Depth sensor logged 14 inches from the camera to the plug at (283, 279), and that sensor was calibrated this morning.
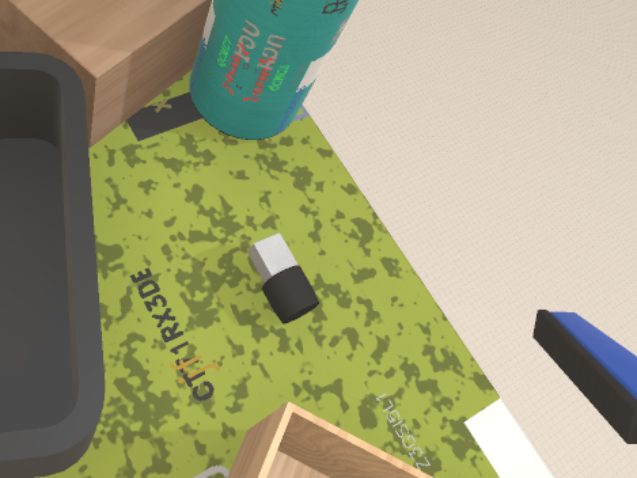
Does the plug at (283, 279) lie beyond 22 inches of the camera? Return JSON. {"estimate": false}
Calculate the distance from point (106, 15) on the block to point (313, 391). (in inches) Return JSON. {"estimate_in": 9}
